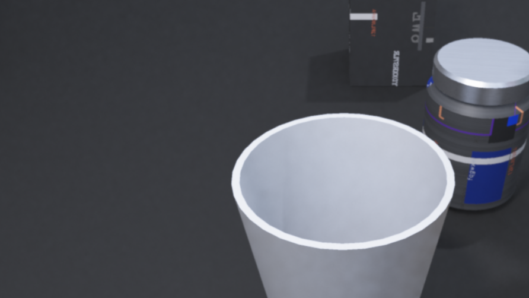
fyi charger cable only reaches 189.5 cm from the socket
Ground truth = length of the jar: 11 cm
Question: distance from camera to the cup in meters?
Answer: 0.323

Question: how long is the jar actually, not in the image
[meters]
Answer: 0.11

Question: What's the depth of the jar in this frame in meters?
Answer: 0.36

